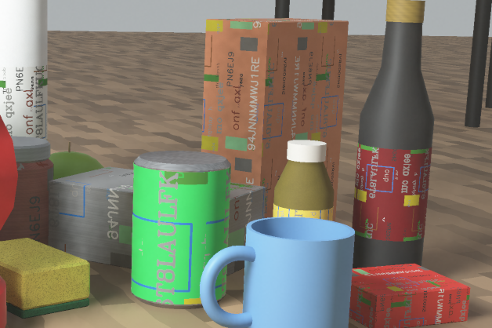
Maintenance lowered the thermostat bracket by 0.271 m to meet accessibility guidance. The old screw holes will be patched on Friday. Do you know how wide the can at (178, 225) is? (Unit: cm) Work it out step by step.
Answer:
Depth ≈ 79.2 cm
Edges: (133, 228), (228, 230)
Apparent span = √((228 - 133)² + (230 - 228)²) = 95 px
Focal length ≈ 1050 px
True span = depth × apparent span / focal length = 79.2 × 95 / 1050 = 7.2 cm
